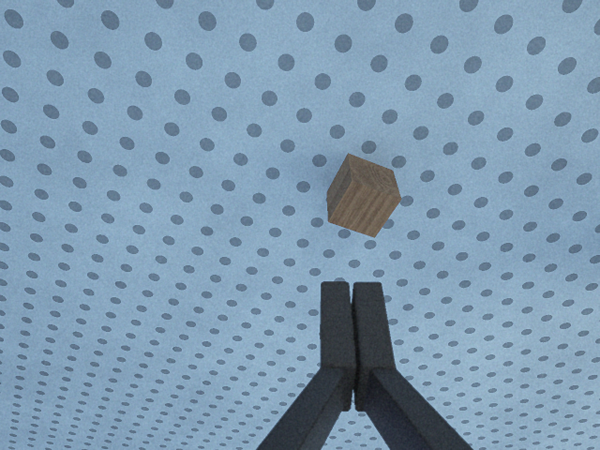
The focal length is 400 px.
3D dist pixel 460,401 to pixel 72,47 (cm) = 44
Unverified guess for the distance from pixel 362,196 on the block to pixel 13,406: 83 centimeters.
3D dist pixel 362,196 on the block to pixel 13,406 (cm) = 46.6
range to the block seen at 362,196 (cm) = 21.8
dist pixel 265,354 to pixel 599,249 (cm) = 27.3
